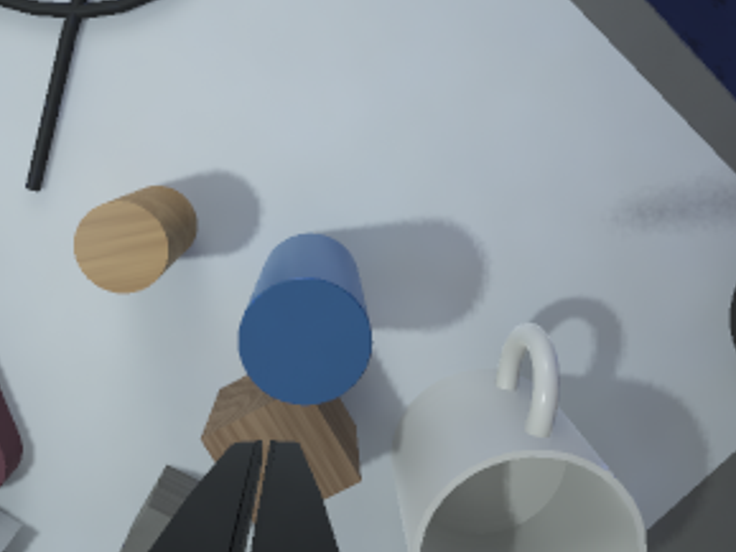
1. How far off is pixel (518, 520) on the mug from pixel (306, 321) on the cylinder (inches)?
about 7.4 in
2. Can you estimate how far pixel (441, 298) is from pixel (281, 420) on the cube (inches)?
about 3.8 in
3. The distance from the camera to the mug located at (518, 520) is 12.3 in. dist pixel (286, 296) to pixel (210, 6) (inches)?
about 5.2 in
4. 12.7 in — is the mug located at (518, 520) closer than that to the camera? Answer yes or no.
yes
